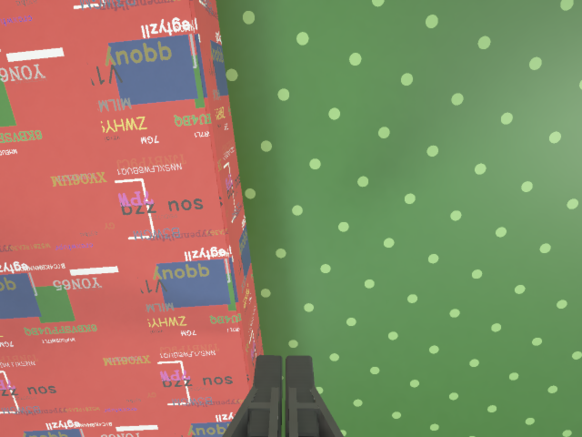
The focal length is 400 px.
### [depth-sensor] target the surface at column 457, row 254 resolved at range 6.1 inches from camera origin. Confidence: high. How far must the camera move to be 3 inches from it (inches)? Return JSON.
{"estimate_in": 3.1}

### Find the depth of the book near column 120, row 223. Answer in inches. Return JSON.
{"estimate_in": 4.8}

